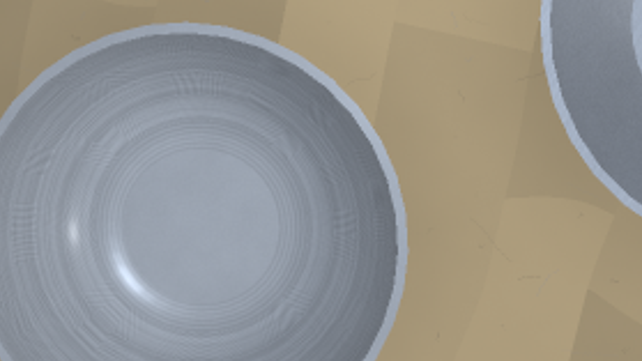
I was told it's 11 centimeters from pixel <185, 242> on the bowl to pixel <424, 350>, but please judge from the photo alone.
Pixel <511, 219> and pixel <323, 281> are 6.6 centimeters apart.
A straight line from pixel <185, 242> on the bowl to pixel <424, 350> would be 8.8 centimeters long.
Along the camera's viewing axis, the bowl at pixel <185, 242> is 40.6 centimeters out.
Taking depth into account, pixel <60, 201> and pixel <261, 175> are 6.5 centimeters apart.
